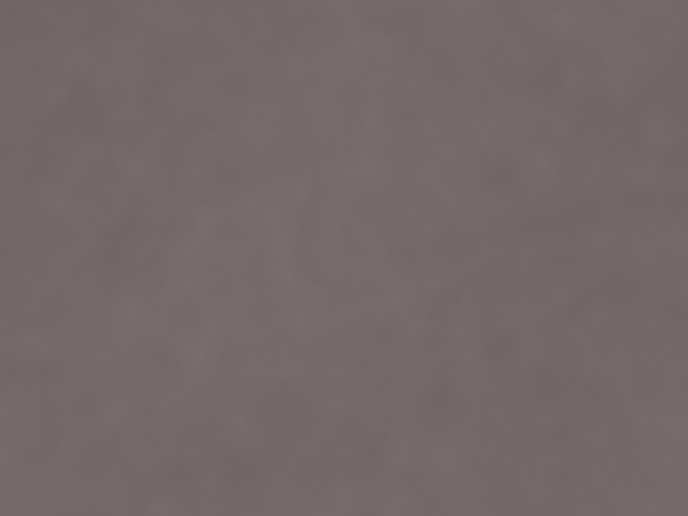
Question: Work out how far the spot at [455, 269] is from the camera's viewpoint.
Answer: About 17.6 inches

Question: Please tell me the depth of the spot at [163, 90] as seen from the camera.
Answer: About 16.1 inches

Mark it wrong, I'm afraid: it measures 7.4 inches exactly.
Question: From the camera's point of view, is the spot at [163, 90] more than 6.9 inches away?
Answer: Yes

